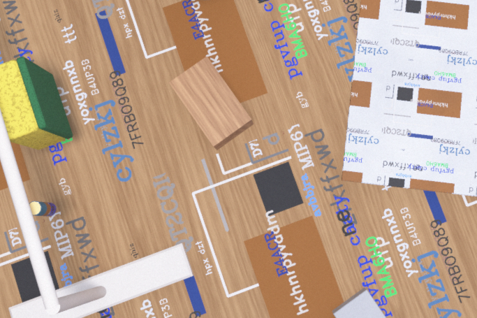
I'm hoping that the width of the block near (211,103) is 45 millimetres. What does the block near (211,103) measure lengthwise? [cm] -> 7.3
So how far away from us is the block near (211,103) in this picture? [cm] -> 82.3
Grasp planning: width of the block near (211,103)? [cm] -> 4
